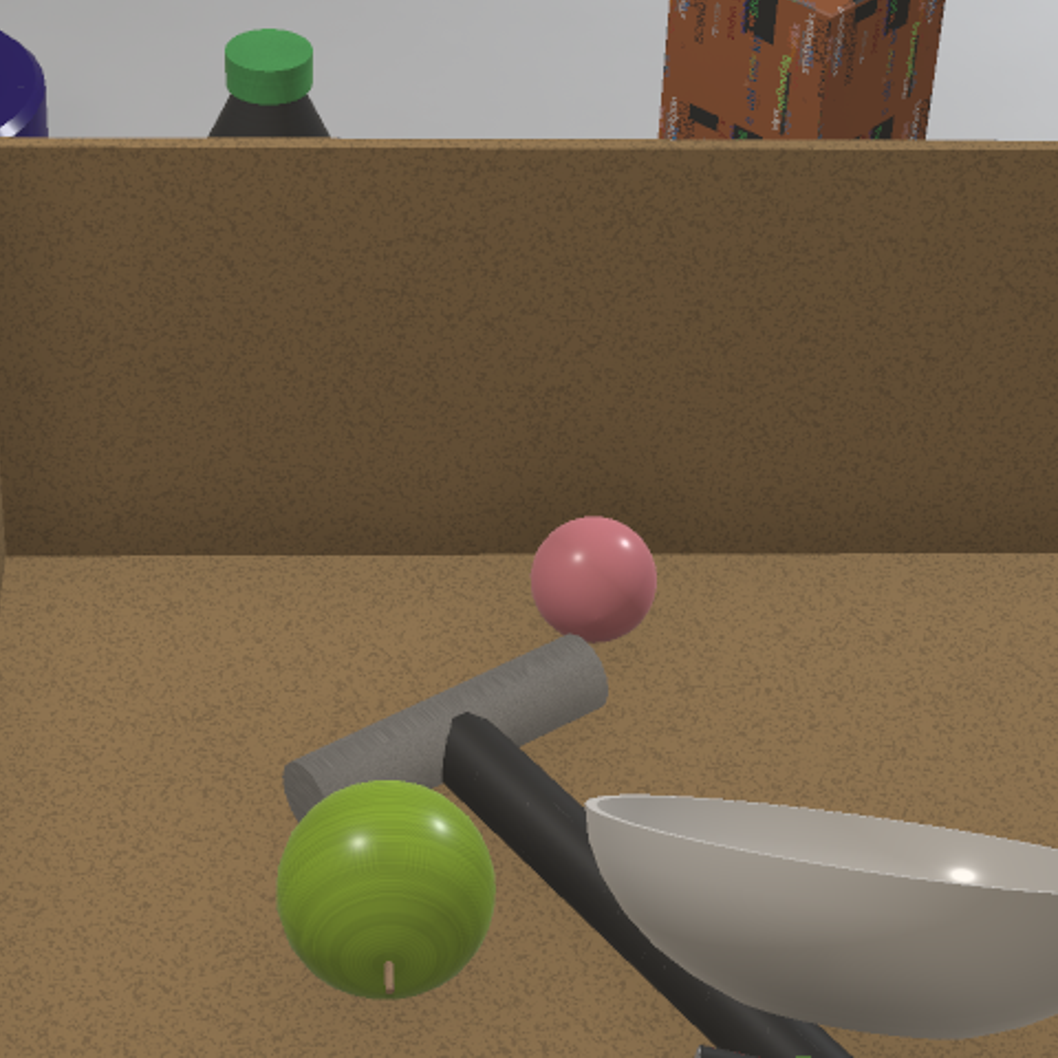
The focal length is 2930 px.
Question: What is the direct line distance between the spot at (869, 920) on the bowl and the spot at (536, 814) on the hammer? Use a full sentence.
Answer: The 3D distance between the spot at (869, 920) on the bowl and the spot at (536, 814) on the hammer comes to 7 in.

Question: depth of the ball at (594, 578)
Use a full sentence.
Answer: The depth of the ball at (594, 578) is 38.3 in.

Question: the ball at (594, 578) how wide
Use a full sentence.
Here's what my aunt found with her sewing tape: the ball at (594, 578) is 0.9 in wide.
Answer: The span of the ball at (594, 578) from edge to edge is 0.9 in.

